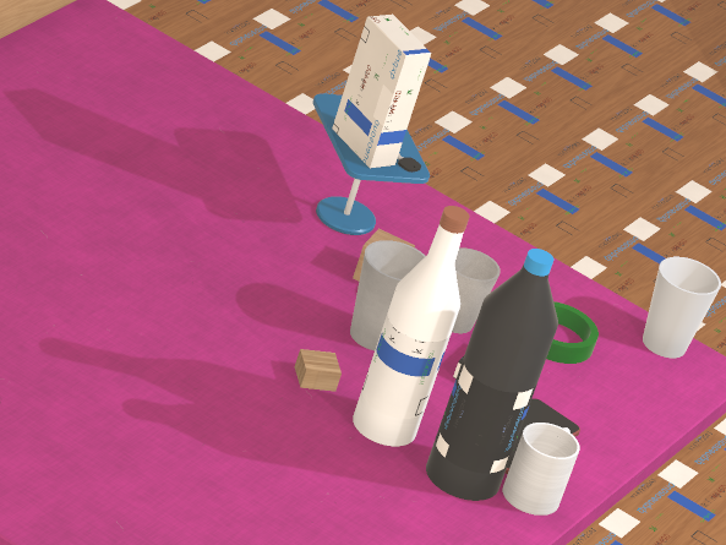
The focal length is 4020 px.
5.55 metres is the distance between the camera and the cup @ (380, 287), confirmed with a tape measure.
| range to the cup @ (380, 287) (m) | 5.55 |
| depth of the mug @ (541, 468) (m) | 5.35 |
